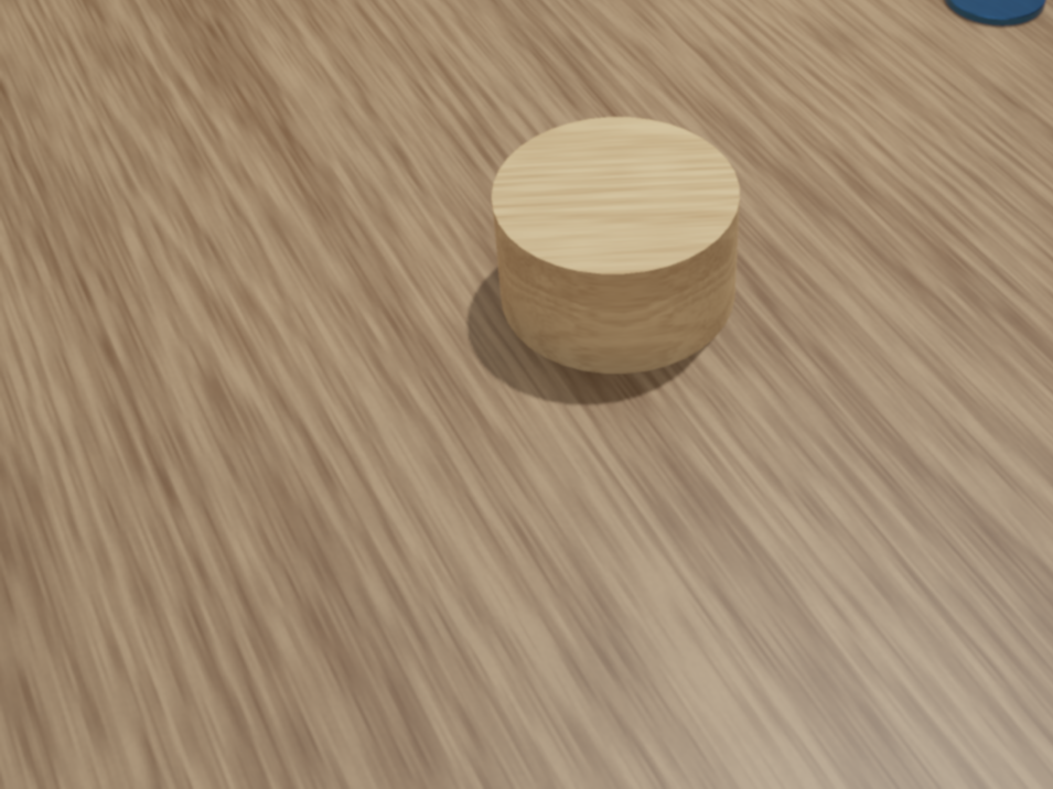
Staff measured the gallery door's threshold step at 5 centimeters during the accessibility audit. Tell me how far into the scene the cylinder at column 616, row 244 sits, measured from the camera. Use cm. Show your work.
Real span ≈ 3.7 cm
Endpoints: (496, 245), (737, 245)
Span in the image = 737 - 496 = 241 px
Focal length ≈ 1530 px
Distance = focal length × real span / span in the image = 1530 × 3.7 / 241 = 23.5 cm
